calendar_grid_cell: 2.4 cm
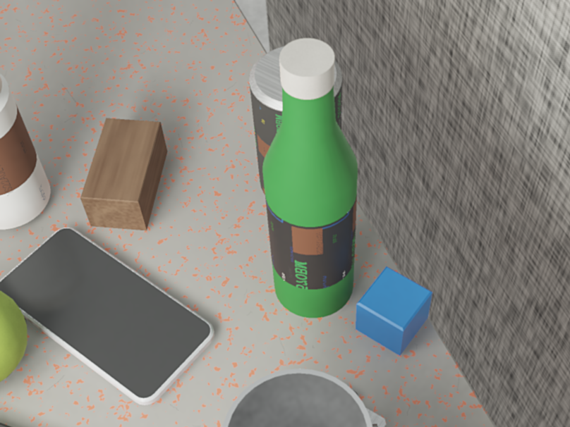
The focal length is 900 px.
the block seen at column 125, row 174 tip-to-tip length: 8.9 cm
